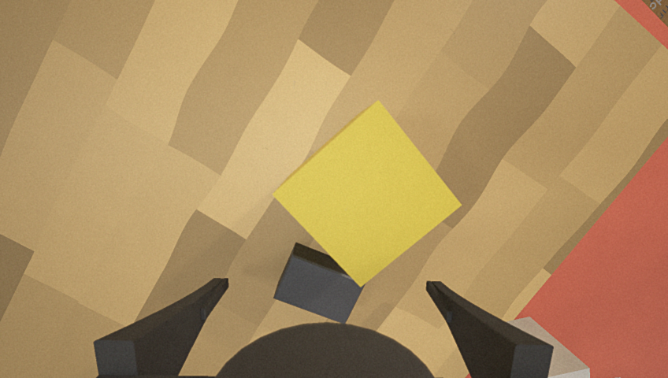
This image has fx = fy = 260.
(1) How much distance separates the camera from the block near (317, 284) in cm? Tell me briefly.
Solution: The block near (317, 284) sits about 13 cm away.
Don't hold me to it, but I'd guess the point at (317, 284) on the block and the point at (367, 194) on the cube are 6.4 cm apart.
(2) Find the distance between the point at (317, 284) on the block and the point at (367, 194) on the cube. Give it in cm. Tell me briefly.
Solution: 6.3 cm or so.
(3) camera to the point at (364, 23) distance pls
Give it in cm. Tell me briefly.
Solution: 12.4 cm, roughly.
